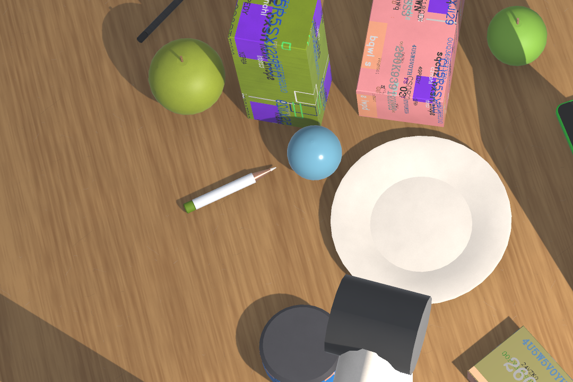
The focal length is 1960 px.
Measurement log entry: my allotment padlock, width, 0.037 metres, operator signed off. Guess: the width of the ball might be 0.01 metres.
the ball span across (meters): 0.06
